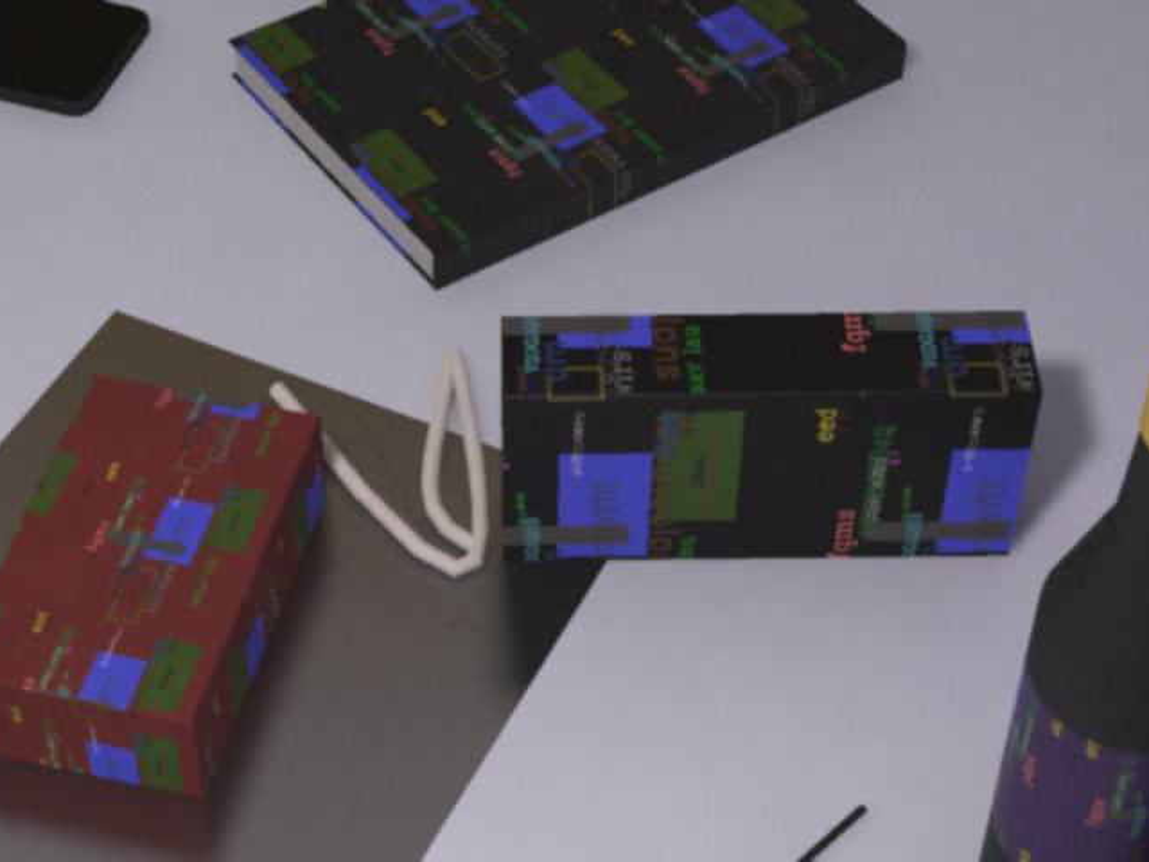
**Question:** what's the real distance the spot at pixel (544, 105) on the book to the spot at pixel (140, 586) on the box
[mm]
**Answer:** About 311 millimetres, straight-line.

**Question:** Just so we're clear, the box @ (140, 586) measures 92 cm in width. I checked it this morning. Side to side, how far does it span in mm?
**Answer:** I think there's been a mix-up: it looks like 92 millimetres, not 92 cm.

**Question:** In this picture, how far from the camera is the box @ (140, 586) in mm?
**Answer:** Around 863 millimetres.

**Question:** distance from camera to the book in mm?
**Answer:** 1070 millimetres or so.

